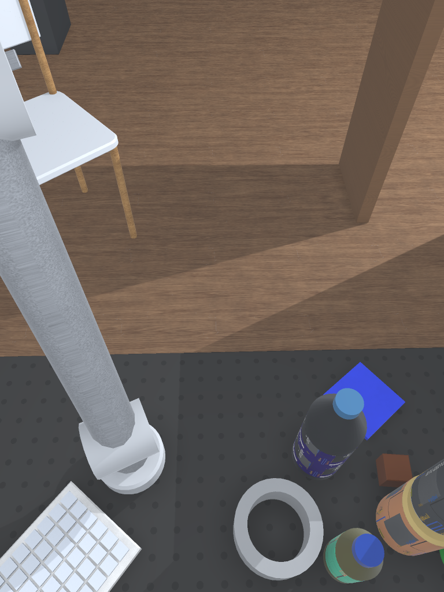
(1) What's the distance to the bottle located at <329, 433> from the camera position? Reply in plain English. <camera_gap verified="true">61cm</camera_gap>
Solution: 61cm.
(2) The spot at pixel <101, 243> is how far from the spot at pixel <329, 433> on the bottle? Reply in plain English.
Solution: It comes to 187.7cm.
